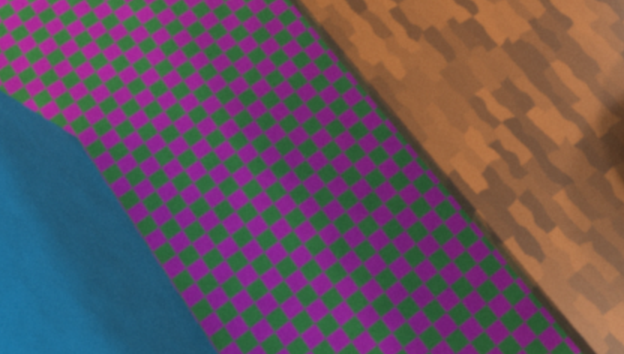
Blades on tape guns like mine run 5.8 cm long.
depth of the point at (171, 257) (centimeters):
112.9
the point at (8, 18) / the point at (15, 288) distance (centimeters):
82.5
